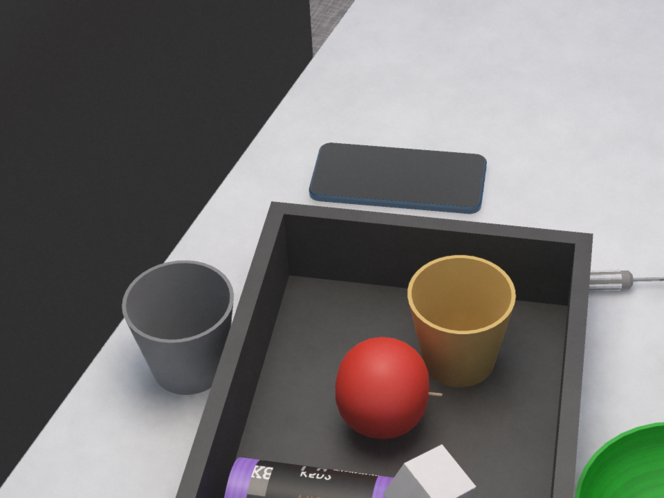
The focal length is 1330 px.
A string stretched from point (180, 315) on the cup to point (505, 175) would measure 0.336 m.
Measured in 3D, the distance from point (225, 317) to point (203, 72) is 0.783 m.
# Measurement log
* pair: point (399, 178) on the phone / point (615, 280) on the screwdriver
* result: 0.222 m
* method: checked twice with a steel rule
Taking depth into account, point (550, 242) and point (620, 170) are 0.199 m apart.
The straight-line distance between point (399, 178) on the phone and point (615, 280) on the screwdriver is 0.222 m.
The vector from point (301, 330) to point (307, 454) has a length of 0.124 m.
